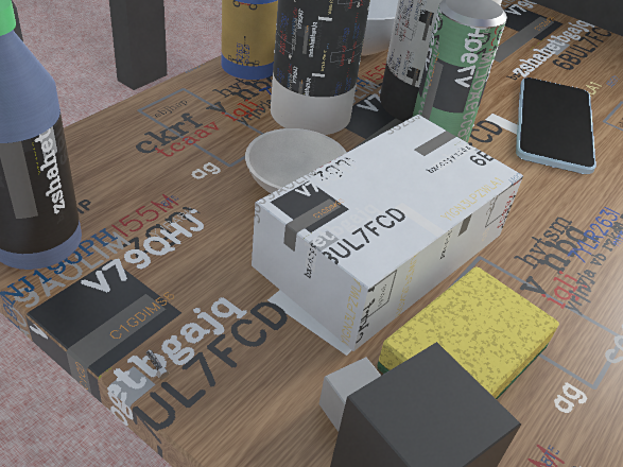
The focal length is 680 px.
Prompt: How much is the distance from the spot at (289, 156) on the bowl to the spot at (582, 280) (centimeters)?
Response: 25.1 centimetres

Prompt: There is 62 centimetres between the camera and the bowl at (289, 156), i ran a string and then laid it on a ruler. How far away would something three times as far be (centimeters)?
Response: 186 centimetres

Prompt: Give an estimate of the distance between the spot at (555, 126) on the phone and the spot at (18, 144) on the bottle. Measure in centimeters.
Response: 52 centimetres

